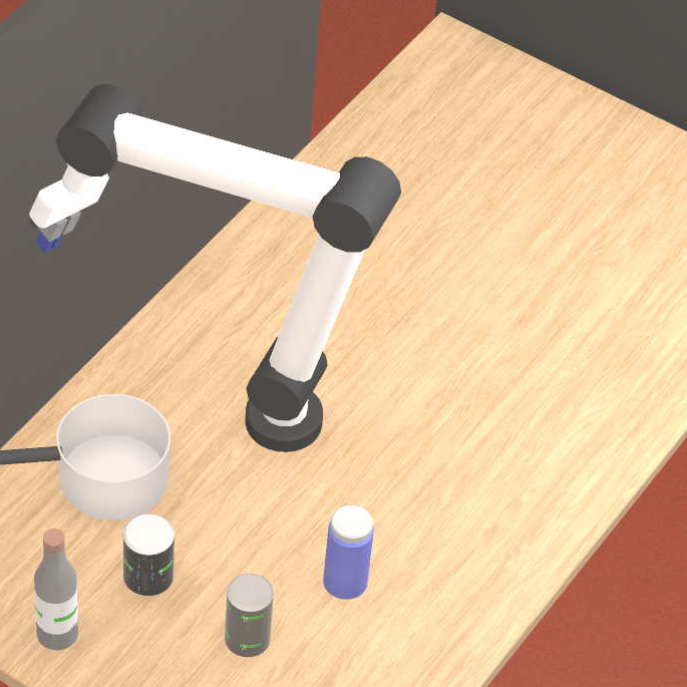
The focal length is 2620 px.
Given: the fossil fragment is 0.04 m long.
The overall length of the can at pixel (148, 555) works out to 0.12 m.
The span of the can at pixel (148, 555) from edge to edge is 0.07 m.
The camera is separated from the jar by 3.75 m.
